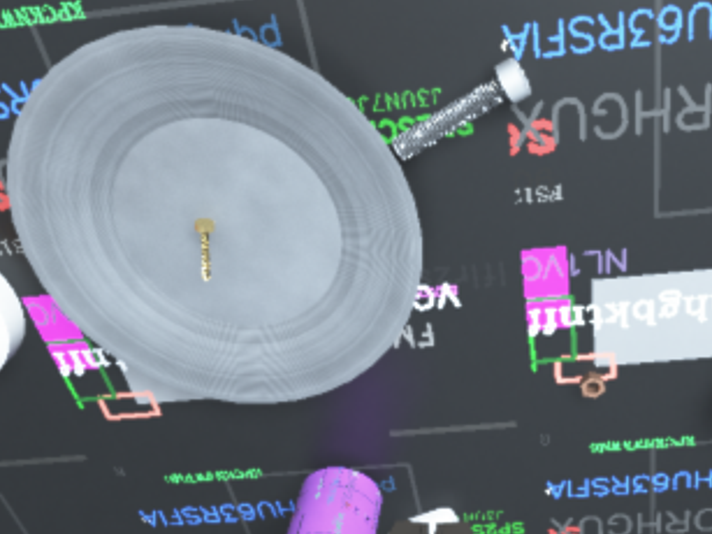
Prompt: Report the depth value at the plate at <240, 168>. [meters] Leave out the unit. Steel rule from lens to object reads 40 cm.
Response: 0.4

